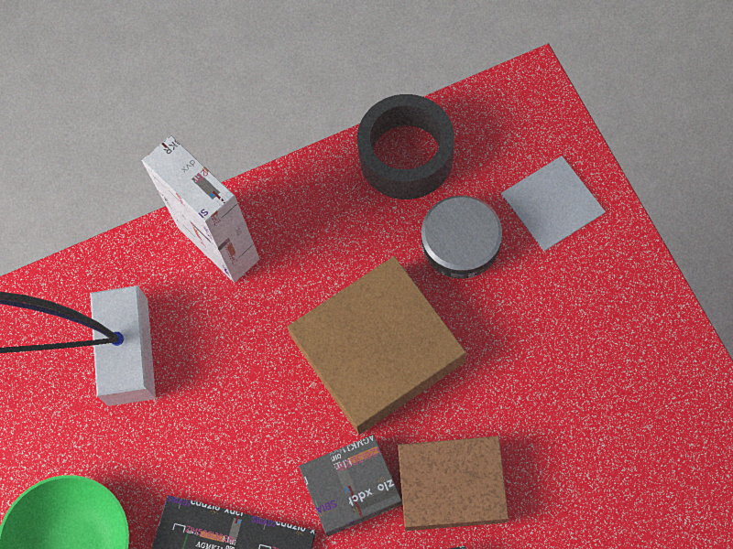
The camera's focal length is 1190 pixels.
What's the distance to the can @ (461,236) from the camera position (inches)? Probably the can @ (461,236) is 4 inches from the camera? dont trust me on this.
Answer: 49 inches
